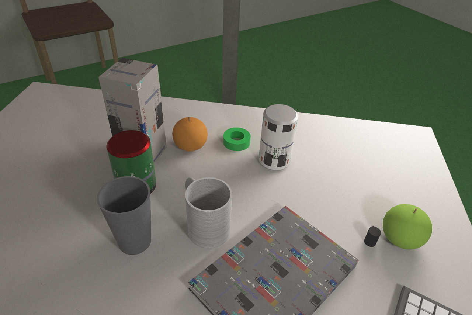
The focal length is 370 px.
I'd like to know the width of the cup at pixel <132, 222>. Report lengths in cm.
roughly 6.6cm
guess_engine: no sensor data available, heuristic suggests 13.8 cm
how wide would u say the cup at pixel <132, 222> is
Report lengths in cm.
roughly 6.6cm
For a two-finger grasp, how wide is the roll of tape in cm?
roughly 5.8cm
